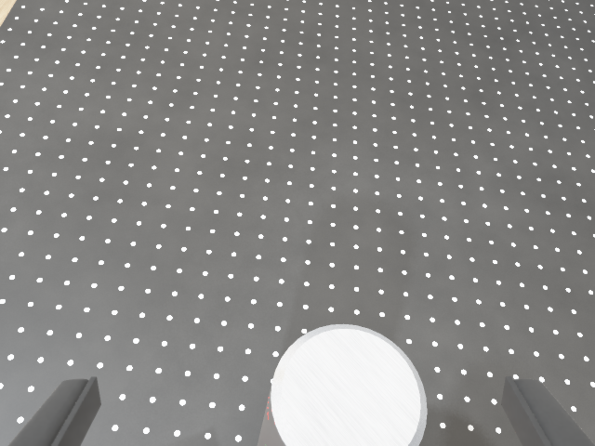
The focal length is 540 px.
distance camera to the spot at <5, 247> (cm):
37.7
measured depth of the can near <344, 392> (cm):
22.3
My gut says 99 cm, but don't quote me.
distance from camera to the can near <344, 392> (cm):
22.3
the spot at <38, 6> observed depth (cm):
53
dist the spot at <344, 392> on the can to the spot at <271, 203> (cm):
22.4
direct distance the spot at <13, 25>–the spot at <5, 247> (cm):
25.1
